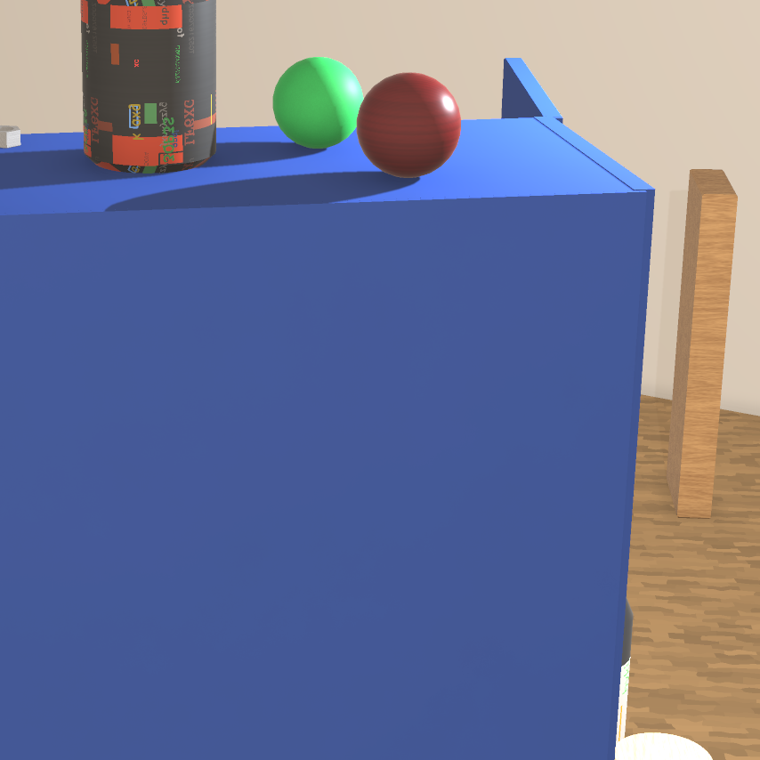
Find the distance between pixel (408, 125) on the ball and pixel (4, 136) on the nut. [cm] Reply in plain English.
roughly 27 centimetres
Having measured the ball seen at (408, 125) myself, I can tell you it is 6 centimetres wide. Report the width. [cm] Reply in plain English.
6 centimetres wide.
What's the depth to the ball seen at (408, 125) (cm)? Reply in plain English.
It's 117 centimetres away.
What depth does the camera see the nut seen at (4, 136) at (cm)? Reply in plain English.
Depth: 129 centimetres.
